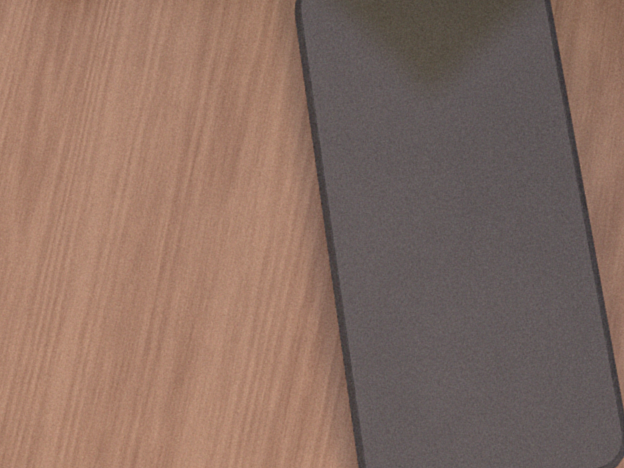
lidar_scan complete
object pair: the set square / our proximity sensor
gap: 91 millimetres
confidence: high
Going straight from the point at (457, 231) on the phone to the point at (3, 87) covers 137 millimetres.
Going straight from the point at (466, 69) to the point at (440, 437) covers 105 millimetres.
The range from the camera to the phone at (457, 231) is 529 millimetres.
